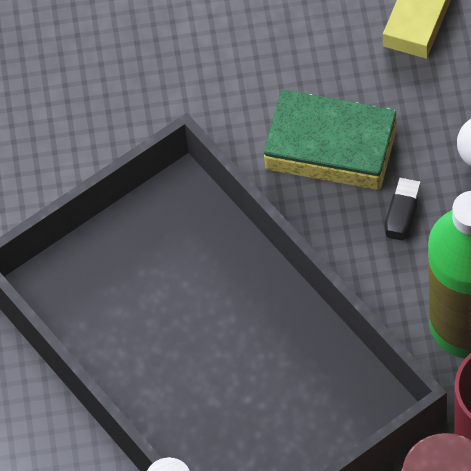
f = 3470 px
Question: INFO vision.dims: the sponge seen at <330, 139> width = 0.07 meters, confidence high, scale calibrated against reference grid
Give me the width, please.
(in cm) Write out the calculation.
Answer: Real size ≈ 7.0 cm (given)
No estimate is needed, so the answer is 7.0 cm.
